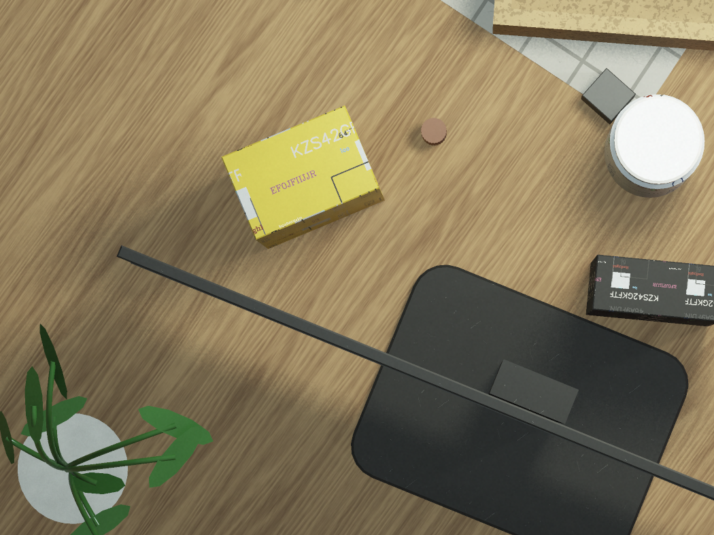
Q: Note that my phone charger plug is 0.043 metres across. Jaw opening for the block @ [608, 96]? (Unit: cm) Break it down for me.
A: Distance from the camera ≈ 285.2 cm
Opposite edges: (593, 83), (622, 109)
Apparent span = √((622 - 593)² + (109 - 83)²) = 39 px
Focal length ≈ 3840 px
True span = distance from the camera × apparent span / focal length = 285.2 × 39 / 3840 = 2.9 cm
